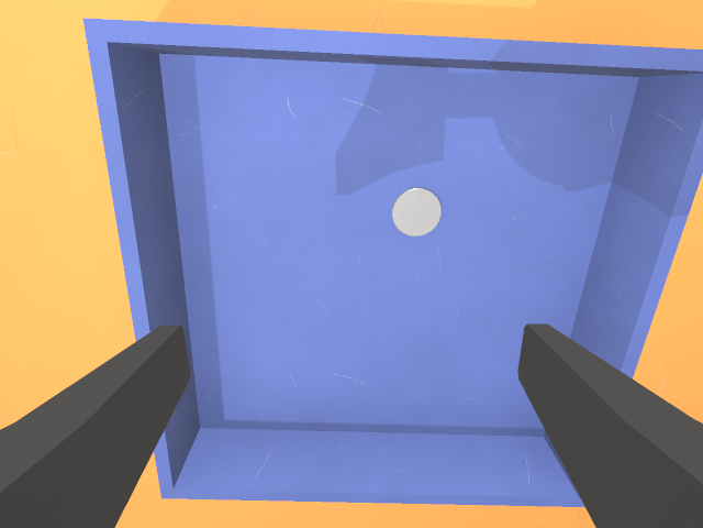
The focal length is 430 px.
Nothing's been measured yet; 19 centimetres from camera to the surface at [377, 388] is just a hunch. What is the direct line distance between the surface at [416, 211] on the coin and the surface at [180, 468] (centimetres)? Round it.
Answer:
18 centimetres
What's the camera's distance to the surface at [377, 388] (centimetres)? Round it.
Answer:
25 centimetres
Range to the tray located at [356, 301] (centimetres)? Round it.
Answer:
23 centimetres
